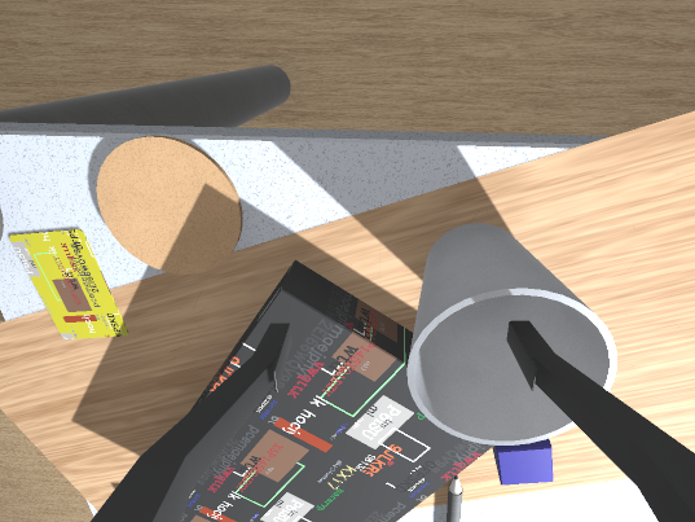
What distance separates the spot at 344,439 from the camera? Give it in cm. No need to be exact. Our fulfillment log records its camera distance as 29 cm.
29 cm
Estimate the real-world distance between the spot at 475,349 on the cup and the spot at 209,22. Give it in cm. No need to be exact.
Approx. 98 cm
